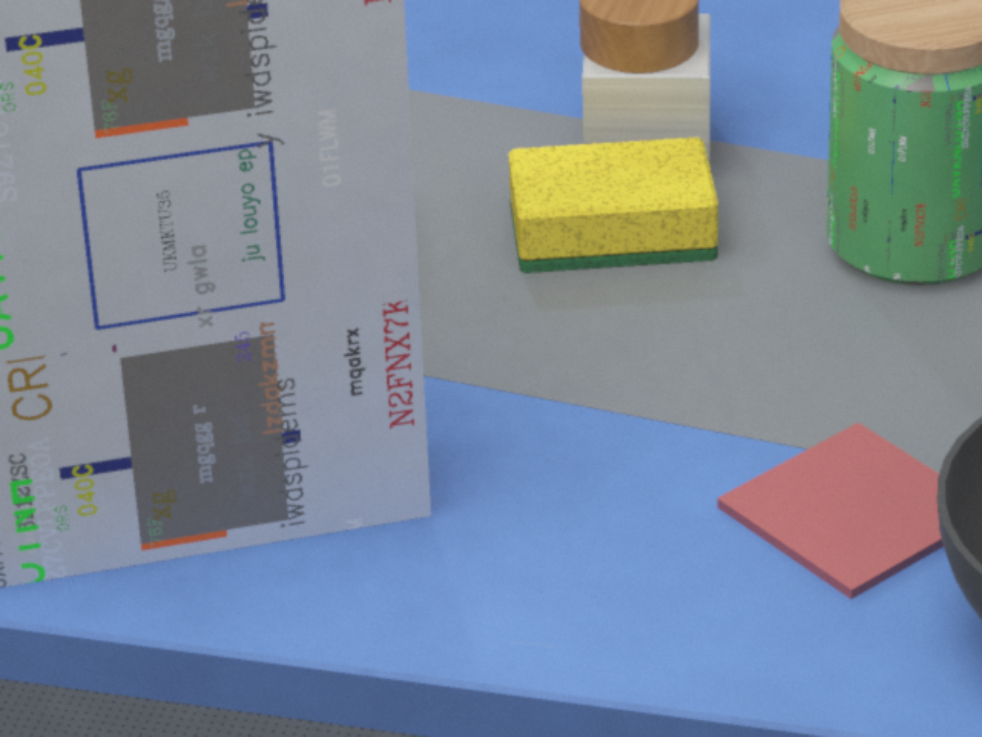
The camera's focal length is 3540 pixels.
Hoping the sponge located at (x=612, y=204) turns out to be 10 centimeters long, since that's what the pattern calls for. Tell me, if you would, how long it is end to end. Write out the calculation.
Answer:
Depth ≈ 151.2 cm
Edges: (511, 211), (716, 198)
Size in pixels = √((716 - 511)² + (211 - 198)²) = 205 px
Physical size = depth · size in pixels / focal length = 151.2 · 205 / 3540 = 8.8 cm
